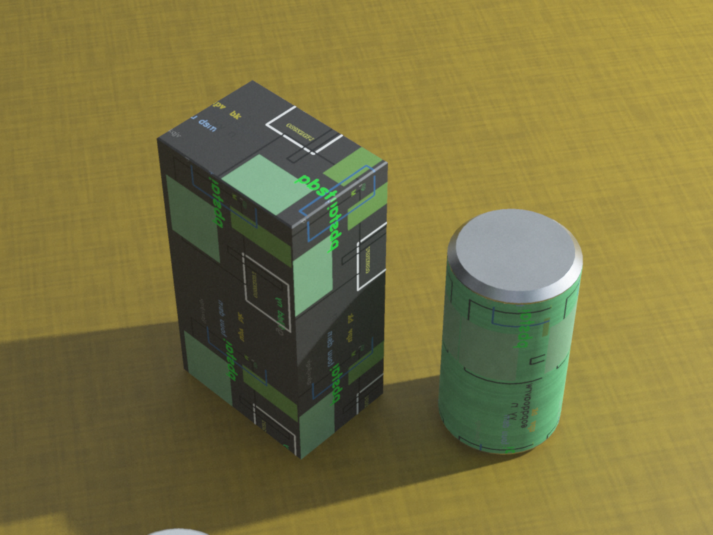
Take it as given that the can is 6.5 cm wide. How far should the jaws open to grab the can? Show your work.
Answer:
True span ≈ 6.5 cm, as given
No estimate is needed, so the answer is 6.5 cm.
